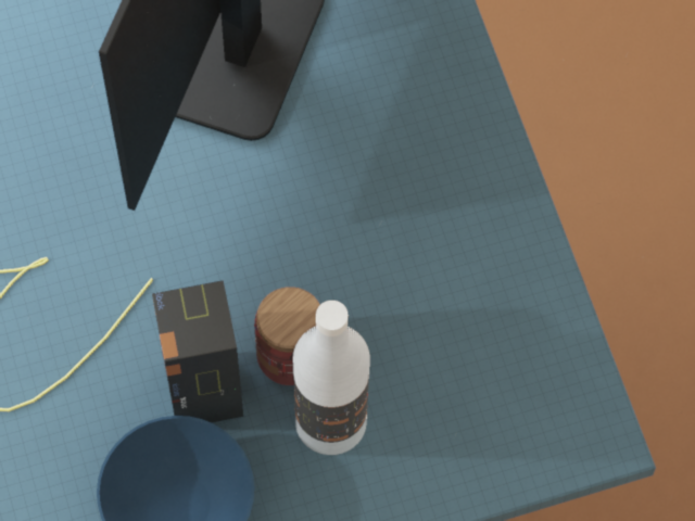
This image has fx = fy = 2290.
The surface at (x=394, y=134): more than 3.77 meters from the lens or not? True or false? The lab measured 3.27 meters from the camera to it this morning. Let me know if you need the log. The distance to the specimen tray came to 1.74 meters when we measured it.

false

